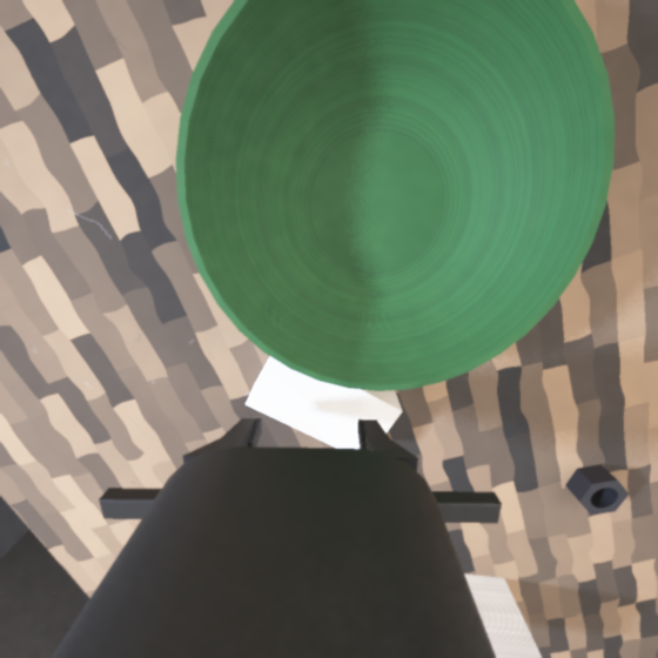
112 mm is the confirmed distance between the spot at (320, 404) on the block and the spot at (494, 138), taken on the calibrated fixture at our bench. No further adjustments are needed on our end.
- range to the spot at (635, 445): 156 mm.
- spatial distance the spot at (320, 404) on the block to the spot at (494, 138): 112 mm.
